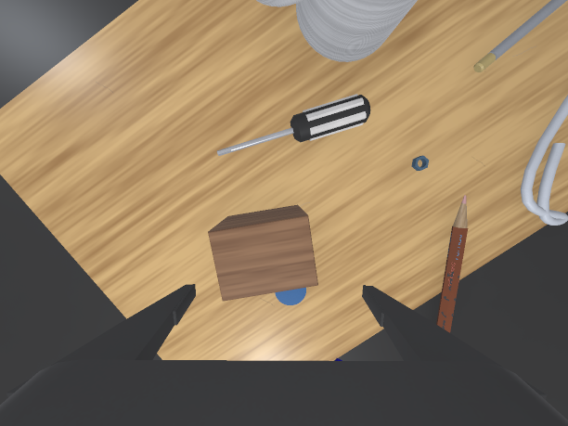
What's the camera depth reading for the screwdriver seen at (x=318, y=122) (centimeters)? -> 15.9 centimetres
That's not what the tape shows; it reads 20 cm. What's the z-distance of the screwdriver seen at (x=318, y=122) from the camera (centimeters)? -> 20 centimetres
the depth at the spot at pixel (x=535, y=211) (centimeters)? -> 23.7 centimetres
